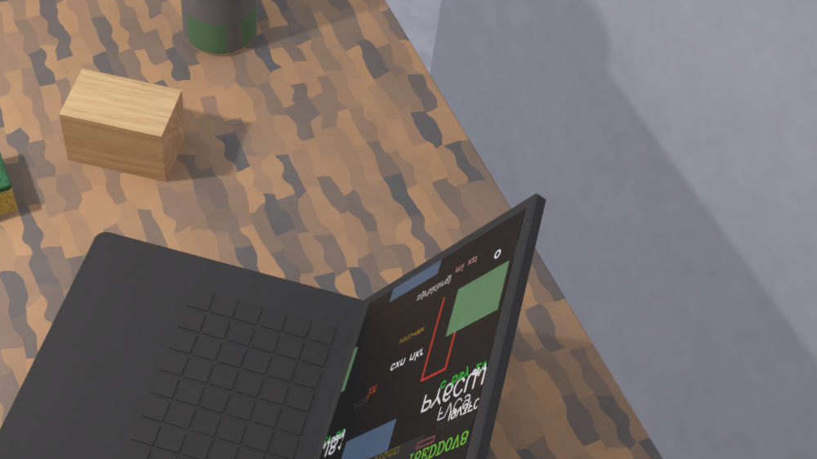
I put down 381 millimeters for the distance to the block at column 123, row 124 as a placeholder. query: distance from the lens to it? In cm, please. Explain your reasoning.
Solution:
Real span ≈ 10.3 cm
Edges: (60, 110), (184, 138)
Span in the image = √((184 - 60)² + (138 - 110)²) = 127 px
Focal length ≈ 1250 px
Distance from the camera = focal length × real span / span in the image = 1250 × 10.3 / 127 = 101.4 cm
